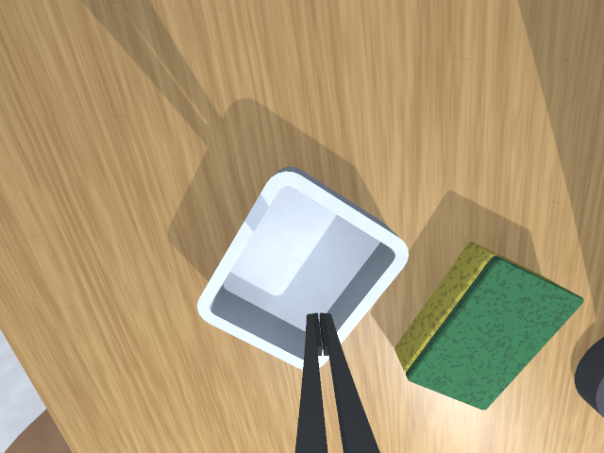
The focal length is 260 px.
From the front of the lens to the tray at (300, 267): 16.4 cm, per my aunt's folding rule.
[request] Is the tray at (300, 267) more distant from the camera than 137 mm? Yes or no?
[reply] Yes
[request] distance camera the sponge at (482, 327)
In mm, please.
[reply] Approx. 148 mm
